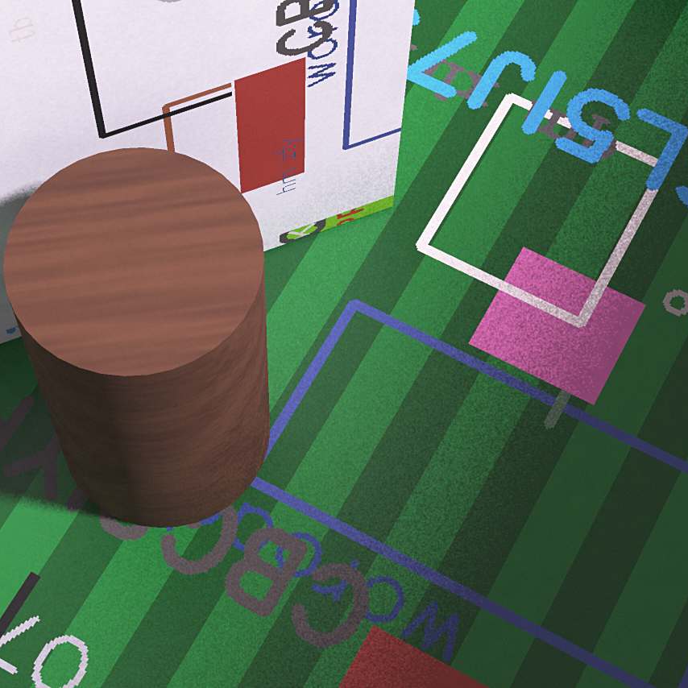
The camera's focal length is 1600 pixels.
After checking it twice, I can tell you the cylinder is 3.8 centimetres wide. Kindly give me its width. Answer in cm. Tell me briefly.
Measured across, the cylinder comes to 3.8 cm.

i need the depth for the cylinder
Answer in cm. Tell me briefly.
The z-distance from the camera to the cylinder is 23.5 cm.

